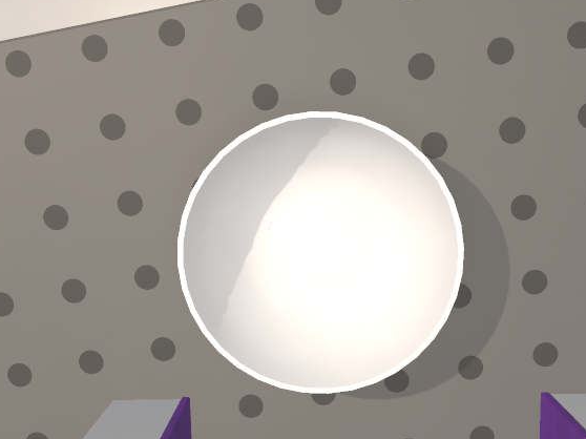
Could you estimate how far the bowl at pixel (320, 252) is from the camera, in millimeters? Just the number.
361
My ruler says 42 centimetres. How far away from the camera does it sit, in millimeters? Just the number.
420
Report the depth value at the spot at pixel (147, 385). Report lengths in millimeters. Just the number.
442
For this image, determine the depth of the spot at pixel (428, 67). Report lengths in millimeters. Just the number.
406
